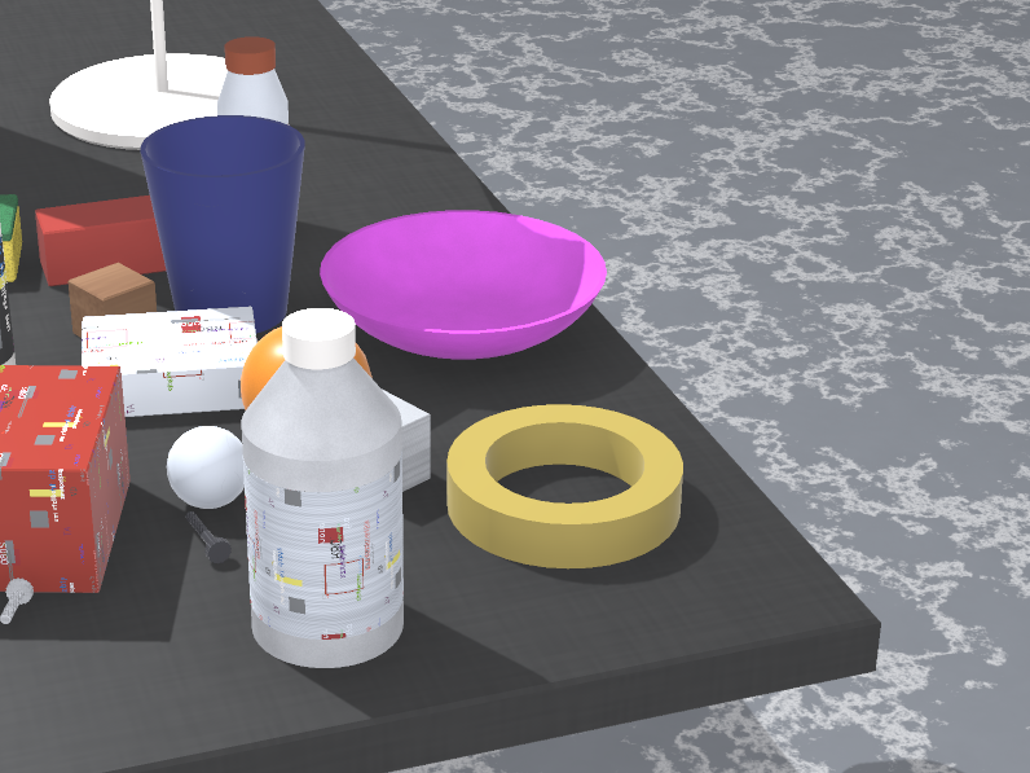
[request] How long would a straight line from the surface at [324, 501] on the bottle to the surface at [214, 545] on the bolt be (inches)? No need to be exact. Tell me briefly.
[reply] Looks like 5 inches.
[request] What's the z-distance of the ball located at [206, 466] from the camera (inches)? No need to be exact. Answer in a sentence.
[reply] It's roughly 39 inches from the lens.
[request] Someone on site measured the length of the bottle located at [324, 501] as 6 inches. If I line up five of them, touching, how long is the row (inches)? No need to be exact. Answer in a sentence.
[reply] That would be 30 inches.
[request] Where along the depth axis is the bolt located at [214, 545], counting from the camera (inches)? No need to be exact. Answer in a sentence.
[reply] The depth is 38 inches.
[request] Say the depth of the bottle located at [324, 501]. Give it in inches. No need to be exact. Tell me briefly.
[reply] Depth: 33 inches.
